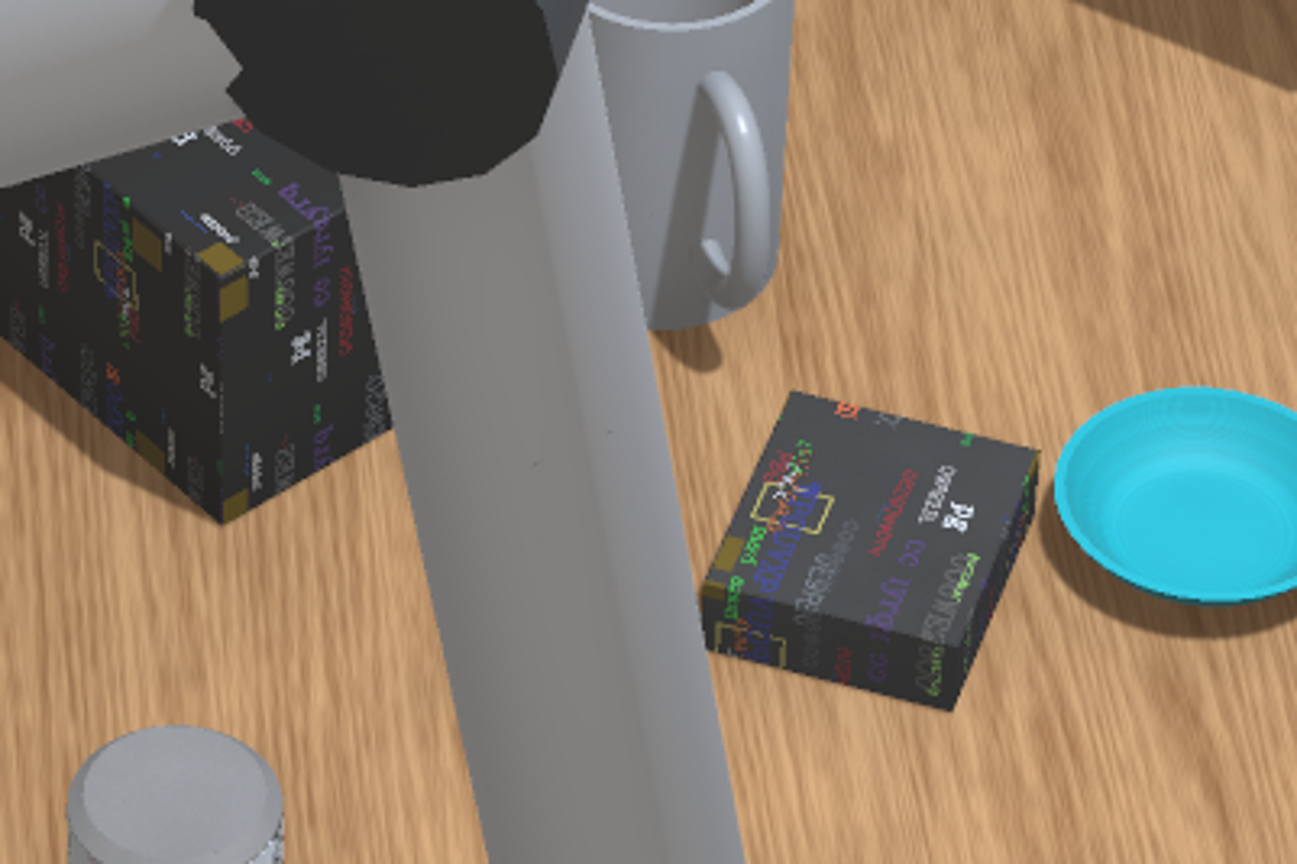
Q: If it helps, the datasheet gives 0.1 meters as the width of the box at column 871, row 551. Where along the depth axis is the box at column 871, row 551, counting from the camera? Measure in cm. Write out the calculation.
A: Physical size ≈ 10.0 cm, as given
Opposite edges: (734, 515), (1003, 583)
Size in pixels = √((1003 − 734)² + (583 − 515)²) = 277 px
Focal length ≈ 7310 px
Distance = focal length × physical size / size in pixels = 7310 × 10.0 / 277 = 263.9 cm
